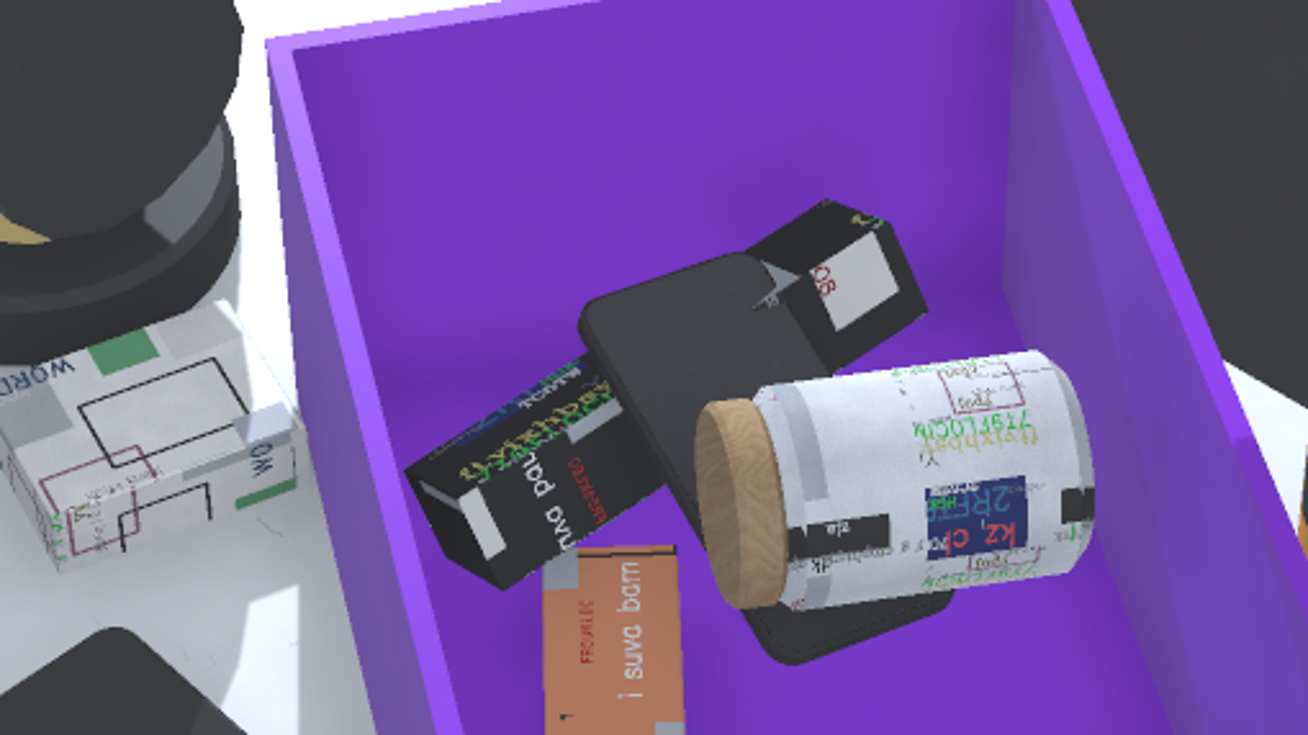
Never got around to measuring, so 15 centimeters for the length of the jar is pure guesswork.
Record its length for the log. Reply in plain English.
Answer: Looks like 12 centimeters.
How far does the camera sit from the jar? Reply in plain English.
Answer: Approximately 155 centimeters.
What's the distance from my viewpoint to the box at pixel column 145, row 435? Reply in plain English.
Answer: 171 centimeters, roughly.
